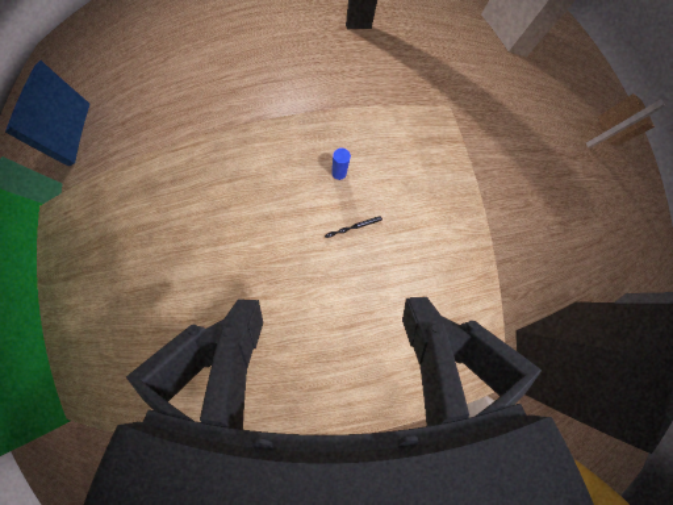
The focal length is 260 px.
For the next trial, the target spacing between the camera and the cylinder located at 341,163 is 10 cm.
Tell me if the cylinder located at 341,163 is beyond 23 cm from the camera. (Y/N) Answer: Y.
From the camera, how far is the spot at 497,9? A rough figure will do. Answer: 116 cm.
